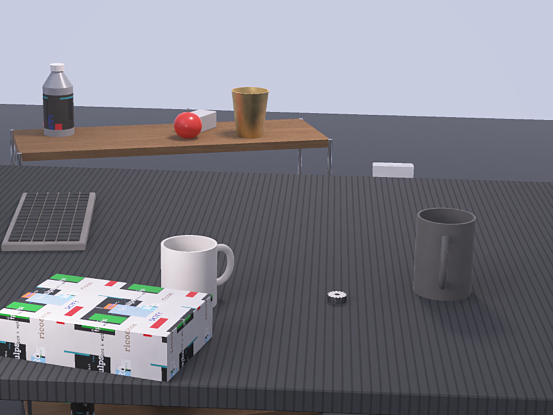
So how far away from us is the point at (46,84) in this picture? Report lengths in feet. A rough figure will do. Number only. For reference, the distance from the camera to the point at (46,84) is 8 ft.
8
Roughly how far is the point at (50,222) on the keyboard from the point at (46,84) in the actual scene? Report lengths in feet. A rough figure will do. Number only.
2
